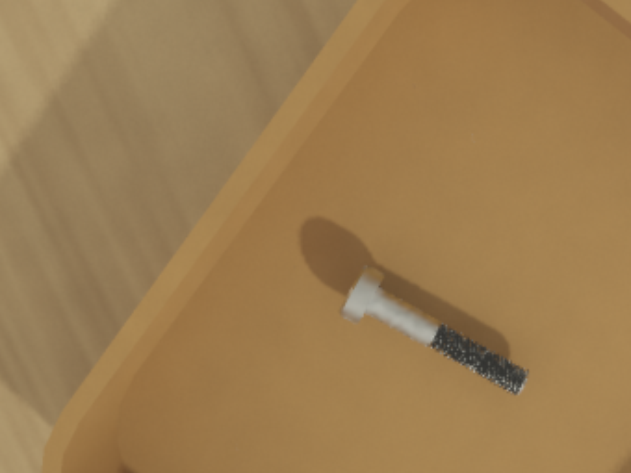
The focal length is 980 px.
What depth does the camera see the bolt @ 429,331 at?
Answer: approx. 19 cm
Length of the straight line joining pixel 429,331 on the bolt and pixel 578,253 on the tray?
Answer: approx. 3.3 cm
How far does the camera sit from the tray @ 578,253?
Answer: approx. 19 cm
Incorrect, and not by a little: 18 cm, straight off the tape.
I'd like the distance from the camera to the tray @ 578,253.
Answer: 18 cm
